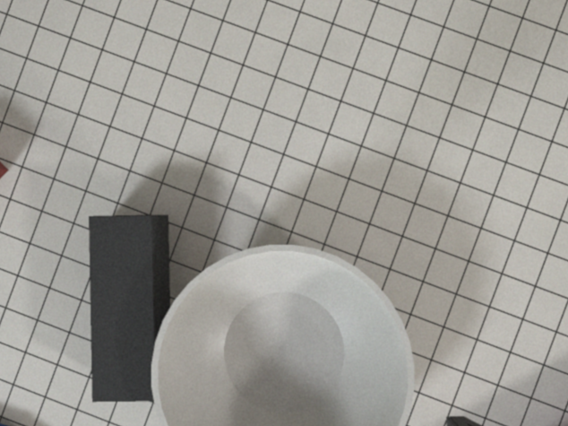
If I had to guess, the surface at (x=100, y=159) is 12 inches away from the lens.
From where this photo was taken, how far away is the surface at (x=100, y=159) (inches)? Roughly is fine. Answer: 10 inches
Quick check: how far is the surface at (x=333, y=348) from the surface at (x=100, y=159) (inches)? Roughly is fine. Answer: 7 inches
